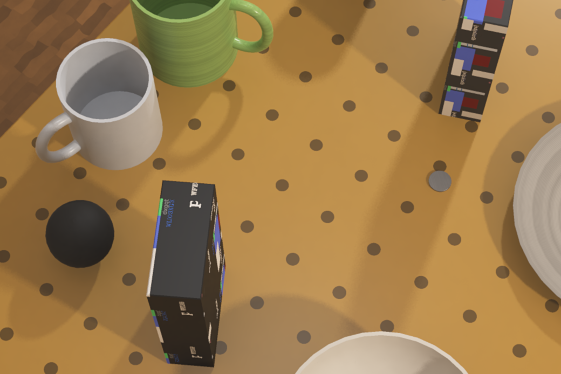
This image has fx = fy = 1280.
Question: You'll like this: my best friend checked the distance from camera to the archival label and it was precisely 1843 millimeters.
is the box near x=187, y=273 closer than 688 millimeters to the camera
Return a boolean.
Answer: false

